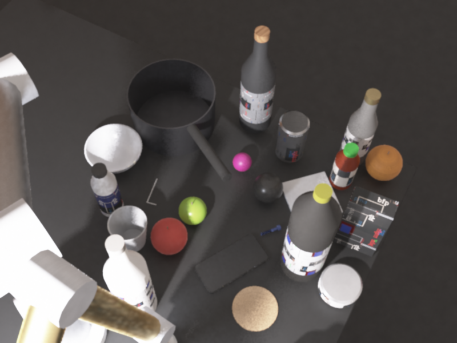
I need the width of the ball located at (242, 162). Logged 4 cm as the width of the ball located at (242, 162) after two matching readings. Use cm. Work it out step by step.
Real size = 4.0 cm (as stated)
No estimate is needed, so the answer is 4.0 cm.
